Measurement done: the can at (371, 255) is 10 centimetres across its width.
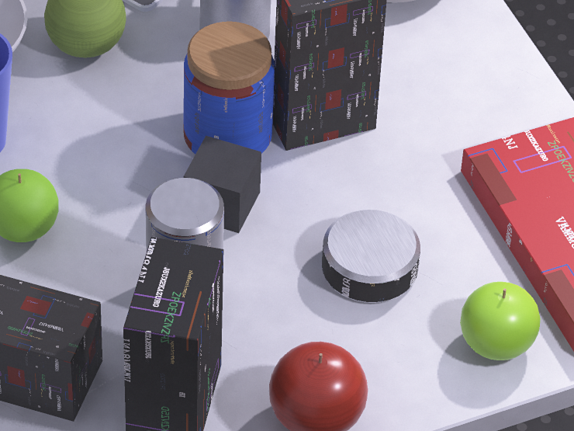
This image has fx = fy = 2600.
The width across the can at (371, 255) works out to 10 centimetres.
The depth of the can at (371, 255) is 268 centimetres.
